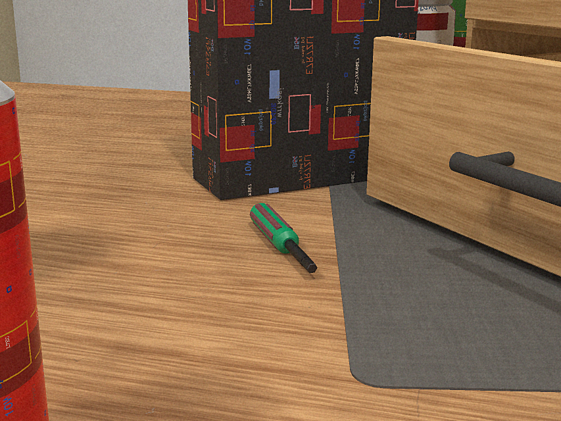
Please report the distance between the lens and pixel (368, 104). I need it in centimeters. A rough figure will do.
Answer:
58cm
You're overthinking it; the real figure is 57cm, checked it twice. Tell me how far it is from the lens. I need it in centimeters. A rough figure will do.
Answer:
57cm
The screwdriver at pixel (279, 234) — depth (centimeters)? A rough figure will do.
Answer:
44cm
